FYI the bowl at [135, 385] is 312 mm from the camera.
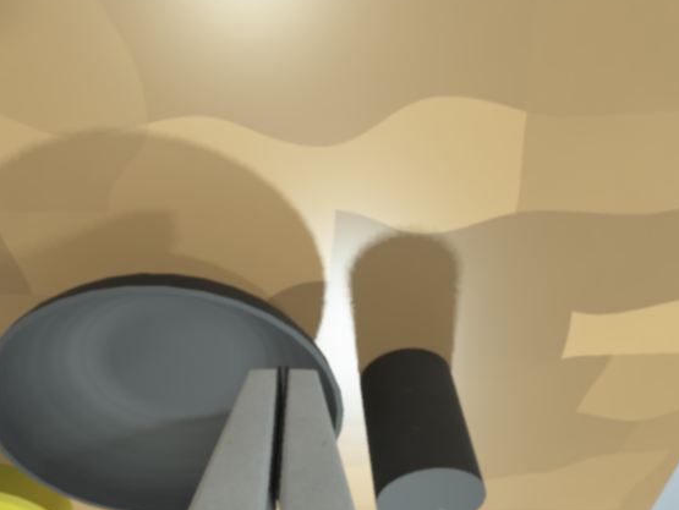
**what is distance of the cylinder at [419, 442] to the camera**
272 mm

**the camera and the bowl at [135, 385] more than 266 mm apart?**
Yes

